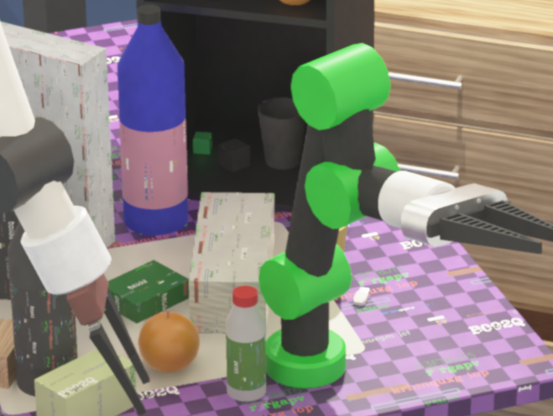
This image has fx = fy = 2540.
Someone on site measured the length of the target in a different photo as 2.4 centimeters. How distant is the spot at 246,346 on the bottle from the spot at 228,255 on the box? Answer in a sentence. The Euclidean distance from the spot at 228,255 on the box to the spot at 246,346 on the bottle measures 22 centimeters.
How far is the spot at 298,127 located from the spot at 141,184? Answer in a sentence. The 3D distance between the spot at 298,127 and the spot at 141,184 comes to 26 centimeters.
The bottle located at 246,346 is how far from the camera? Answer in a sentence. Measured from the camera, the bottle located at 246,346 is 301 centimeters away.
